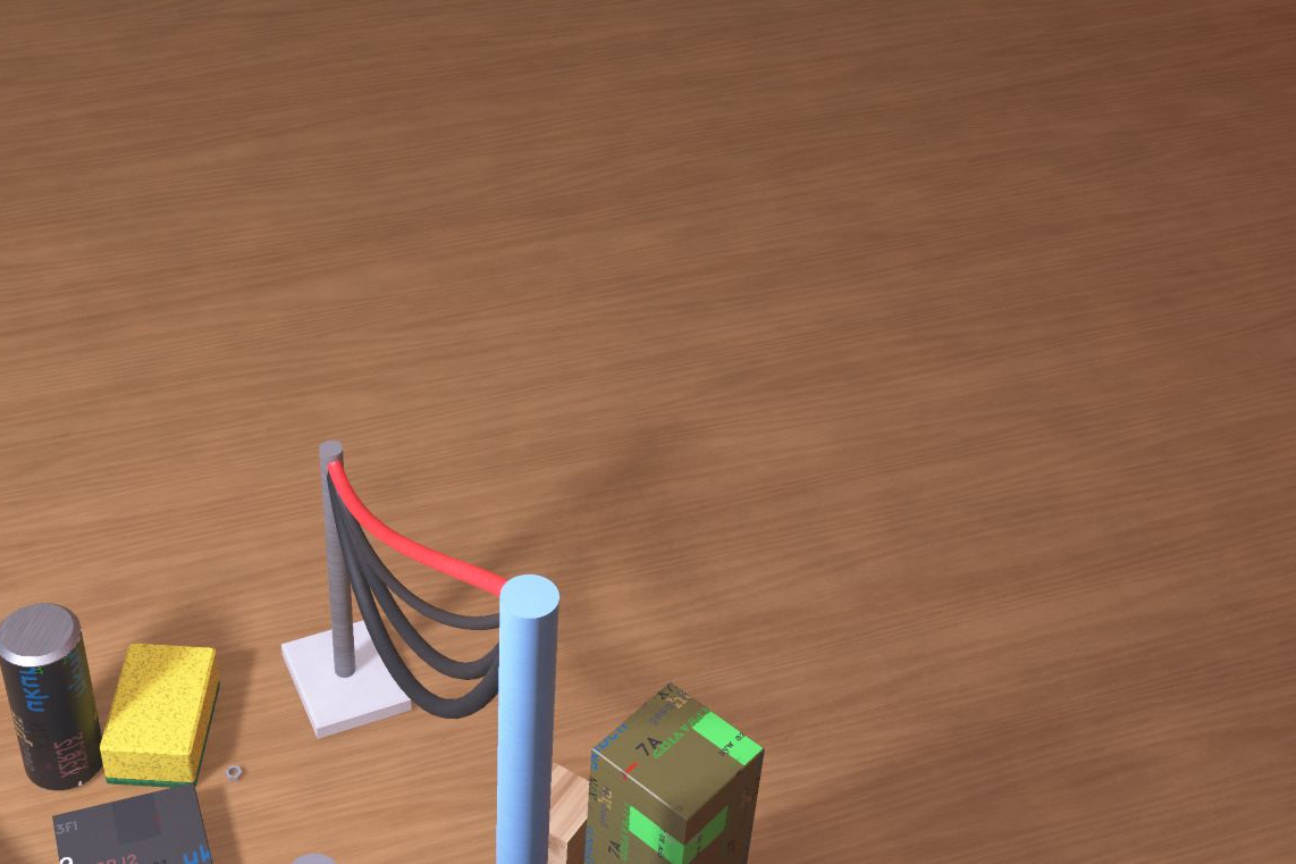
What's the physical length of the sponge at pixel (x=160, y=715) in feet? 0.3 feet
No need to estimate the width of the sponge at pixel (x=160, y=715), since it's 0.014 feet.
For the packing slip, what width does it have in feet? That 0.014 feet doesn't fit this picture. I'd estimate 0.2 feet.
